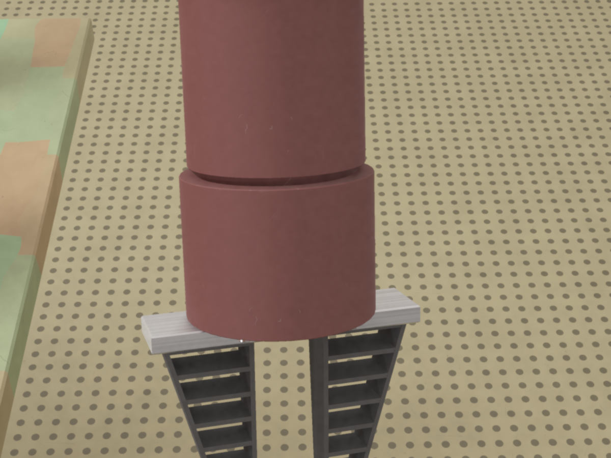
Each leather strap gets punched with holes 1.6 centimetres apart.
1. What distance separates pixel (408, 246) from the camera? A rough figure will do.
204 centimetres
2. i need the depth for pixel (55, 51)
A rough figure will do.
106 centimetres
